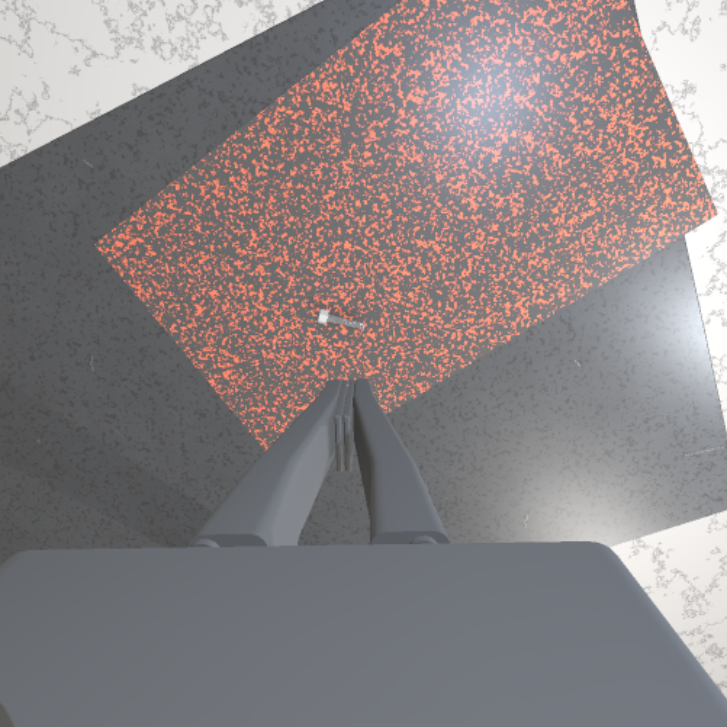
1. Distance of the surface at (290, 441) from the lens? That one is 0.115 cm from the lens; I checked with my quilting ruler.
Roughly 0.115 m. The 0.115 cm figure must have the wrong number or unit.
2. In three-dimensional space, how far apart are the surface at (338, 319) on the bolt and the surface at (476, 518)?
approx. 0.283 m
